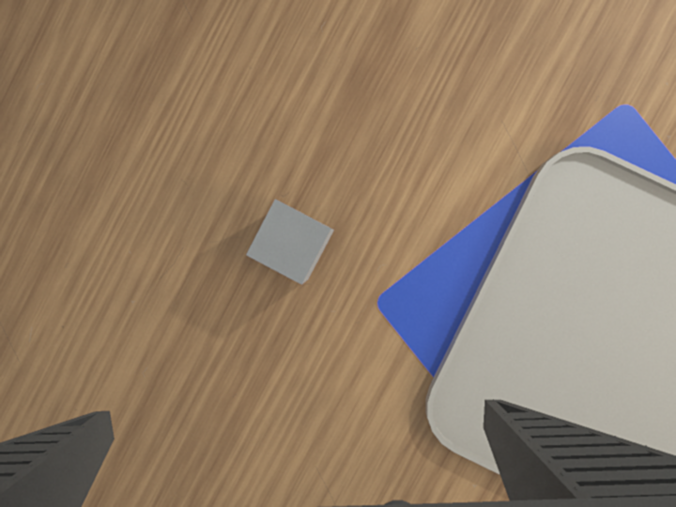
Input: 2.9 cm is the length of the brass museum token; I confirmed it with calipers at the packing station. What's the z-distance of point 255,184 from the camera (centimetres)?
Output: roughly 40.3 cm
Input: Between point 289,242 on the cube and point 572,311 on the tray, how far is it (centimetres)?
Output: roughly 23.4 cm
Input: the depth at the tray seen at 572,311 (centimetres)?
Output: roughly 39.2 cm
